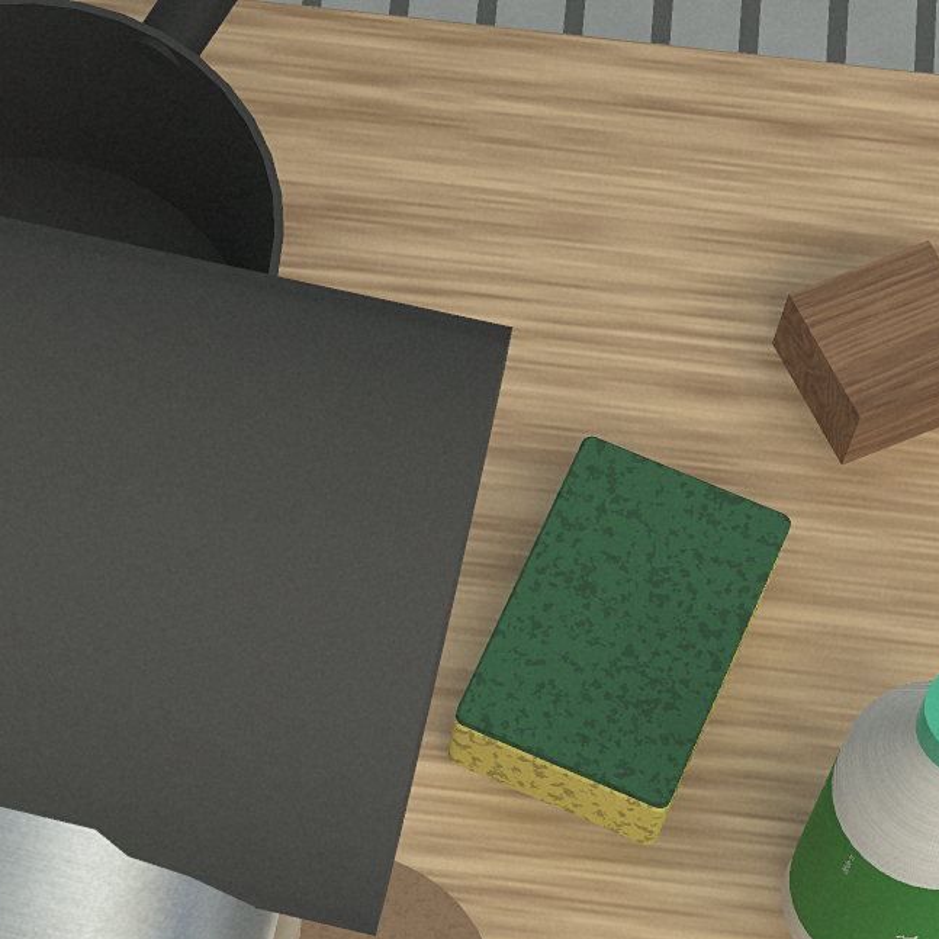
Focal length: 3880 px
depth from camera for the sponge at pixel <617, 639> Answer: 1.24 metres
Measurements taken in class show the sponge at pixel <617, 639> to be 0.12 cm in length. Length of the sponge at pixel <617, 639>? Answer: That 0.12 cm doesn't fit this picture. I'd estimate 0.12 metres.
